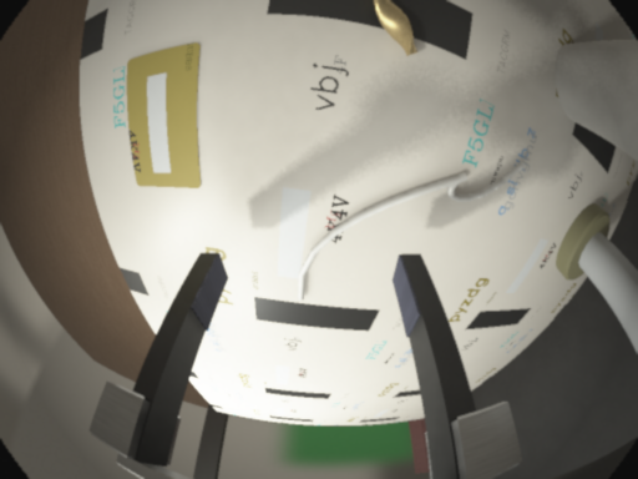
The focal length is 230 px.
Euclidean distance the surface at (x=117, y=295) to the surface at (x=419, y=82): 213.5 centimetres
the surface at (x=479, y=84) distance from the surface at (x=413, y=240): 10.7 centimetres
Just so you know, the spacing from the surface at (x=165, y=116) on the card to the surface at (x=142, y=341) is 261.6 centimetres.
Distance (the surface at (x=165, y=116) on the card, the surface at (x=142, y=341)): 261.6 centimetres
